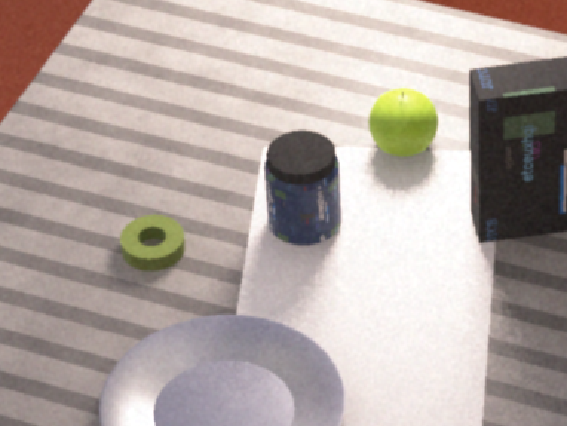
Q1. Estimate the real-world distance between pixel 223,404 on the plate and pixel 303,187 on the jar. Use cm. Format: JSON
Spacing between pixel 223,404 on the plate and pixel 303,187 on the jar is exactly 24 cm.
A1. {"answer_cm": 24}

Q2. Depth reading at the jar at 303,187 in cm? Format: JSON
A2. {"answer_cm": 285}

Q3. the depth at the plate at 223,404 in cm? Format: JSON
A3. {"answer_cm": 275}

